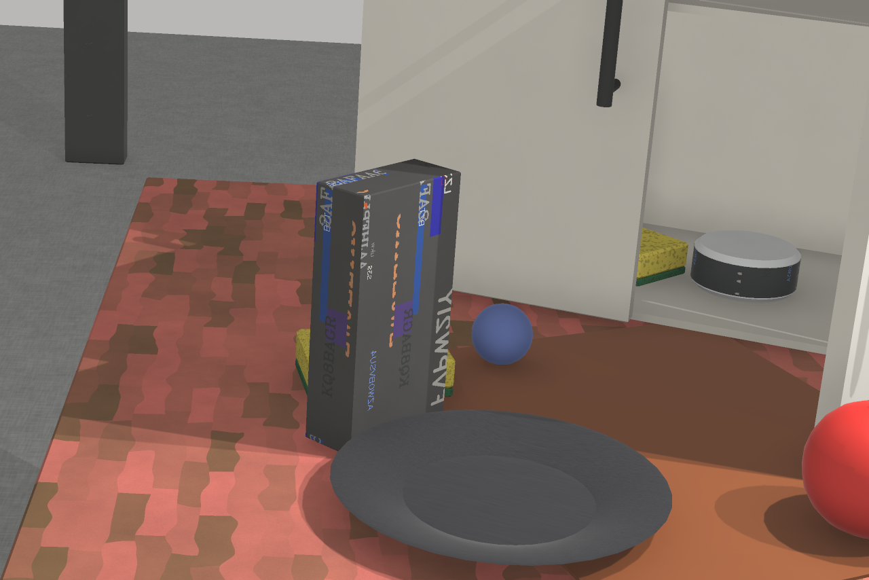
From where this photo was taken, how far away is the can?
125.1 centimeters
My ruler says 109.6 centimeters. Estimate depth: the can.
109.6 centimeters
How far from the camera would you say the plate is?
81.7 centimeters
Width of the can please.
7.3 centimeters
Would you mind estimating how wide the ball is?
3.6 centimeters
